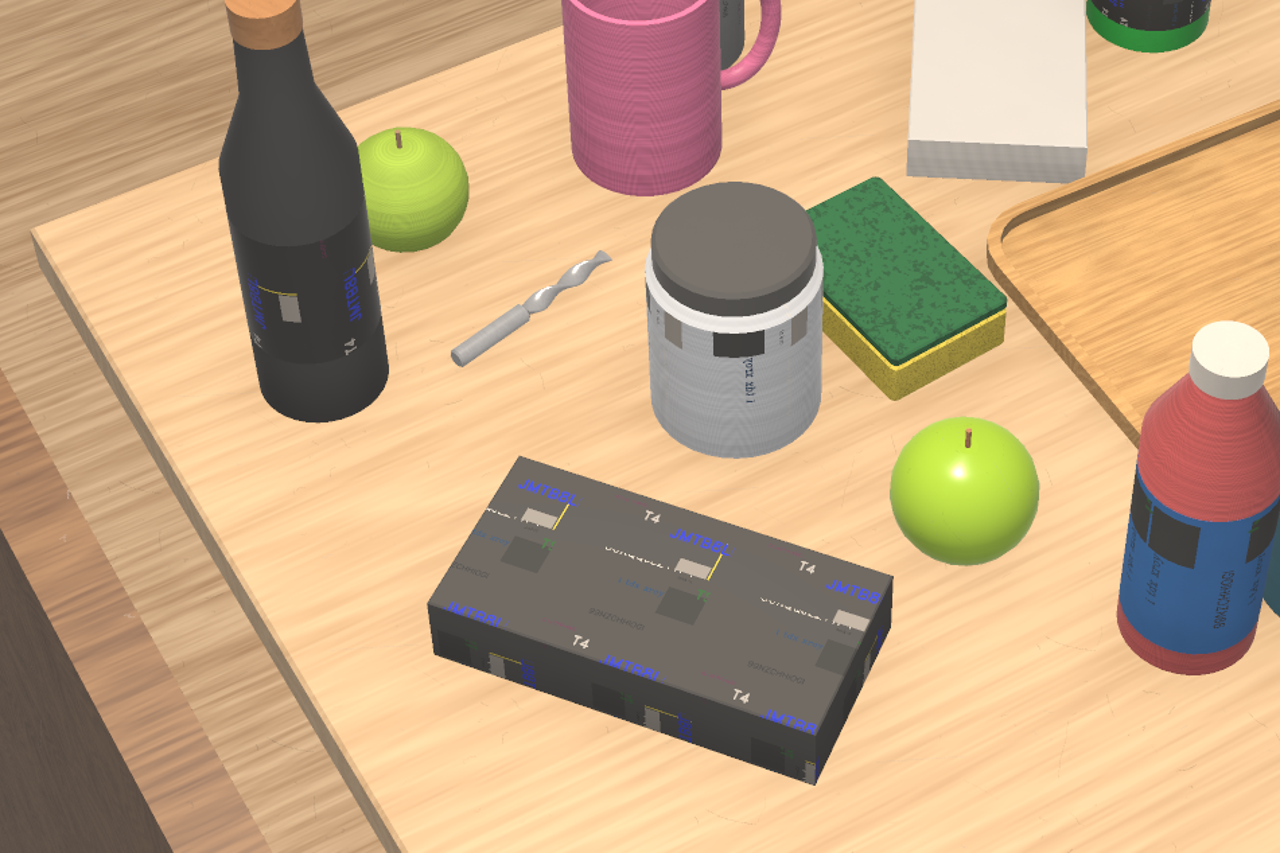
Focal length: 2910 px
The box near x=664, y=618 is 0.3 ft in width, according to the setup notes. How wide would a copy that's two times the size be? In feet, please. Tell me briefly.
Going by the figure you gave, it's 0.6 ft.
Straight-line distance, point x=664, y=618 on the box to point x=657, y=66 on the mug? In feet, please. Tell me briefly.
0.9 ft
